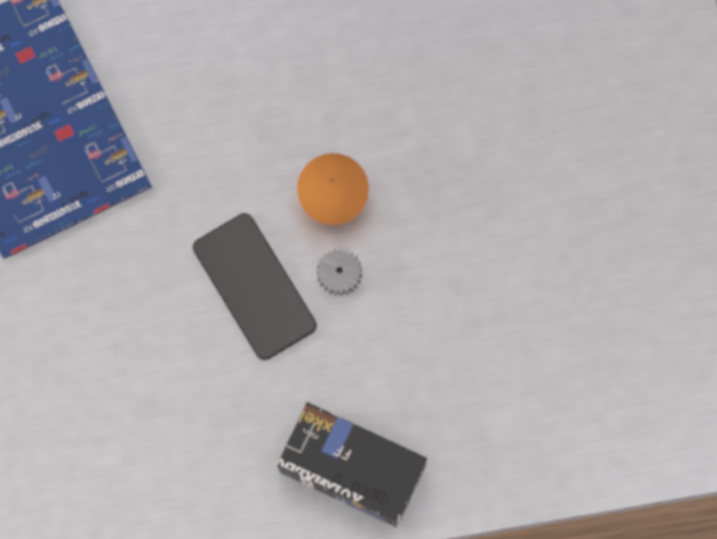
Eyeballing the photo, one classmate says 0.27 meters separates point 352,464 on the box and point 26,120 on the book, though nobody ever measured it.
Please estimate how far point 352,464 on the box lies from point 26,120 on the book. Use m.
0.5 meters
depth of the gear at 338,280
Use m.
2.14 meters
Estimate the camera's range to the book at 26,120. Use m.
2.18 meters
